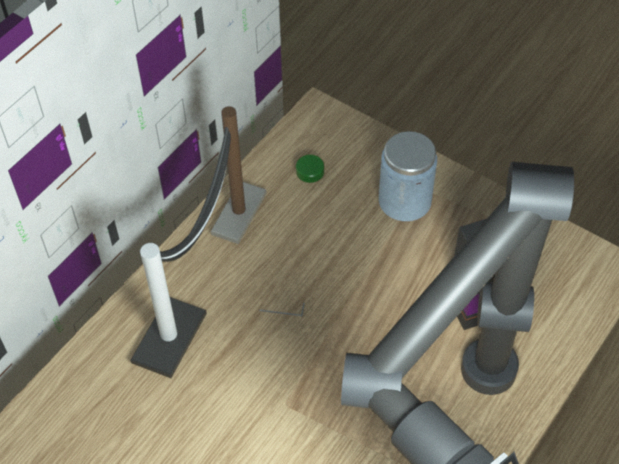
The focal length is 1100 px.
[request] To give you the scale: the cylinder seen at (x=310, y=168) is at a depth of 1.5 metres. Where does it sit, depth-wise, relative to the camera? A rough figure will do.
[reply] 1.5 metres
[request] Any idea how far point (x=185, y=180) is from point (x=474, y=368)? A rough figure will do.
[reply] 0.5 metres
